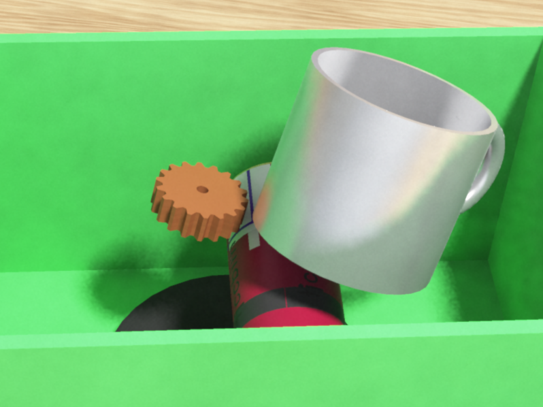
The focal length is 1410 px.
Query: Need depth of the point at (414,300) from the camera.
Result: 32 in
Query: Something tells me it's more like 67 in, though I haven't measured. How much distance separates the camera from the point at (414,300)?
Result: 32 in
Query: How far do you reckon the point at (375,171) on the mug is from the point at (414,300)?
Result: 9 in
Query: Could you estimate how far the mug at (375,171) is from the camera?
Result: 24 in
